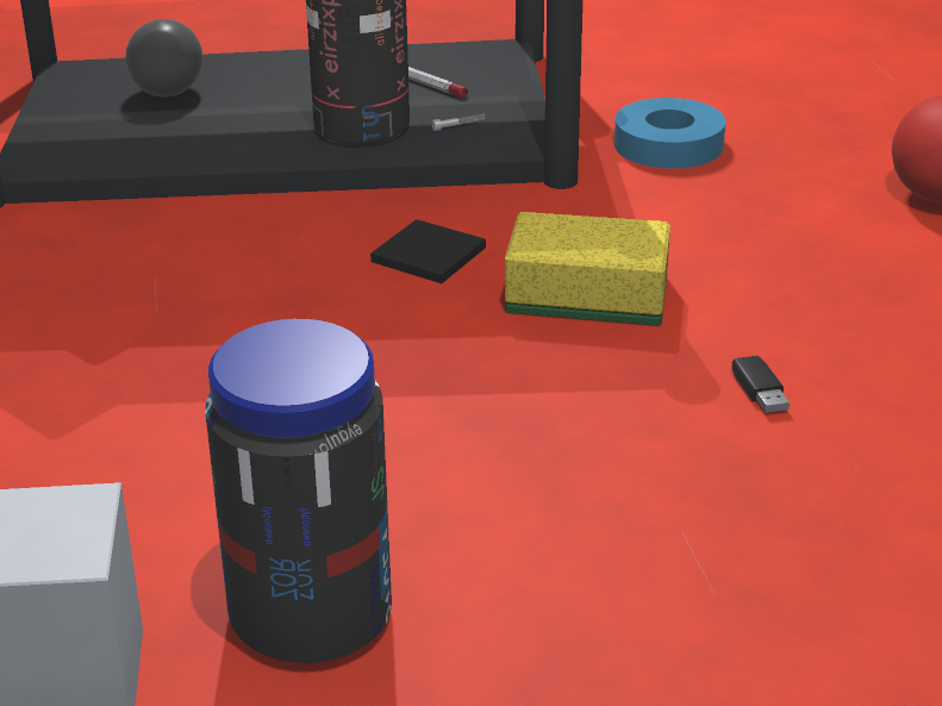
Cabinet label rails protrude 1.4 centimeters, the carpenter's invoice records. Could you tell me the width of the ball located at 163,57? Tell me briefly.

5.5 centimeters, roughly.

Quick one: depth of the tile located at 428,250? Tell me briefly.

Depth: 91 centimeters.

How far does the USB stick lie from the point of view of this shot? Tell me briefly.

It's 76.2 centimeters away.

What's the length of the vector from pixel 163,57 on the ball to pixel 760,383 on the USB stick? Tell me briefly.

About 49.7 centimeters.

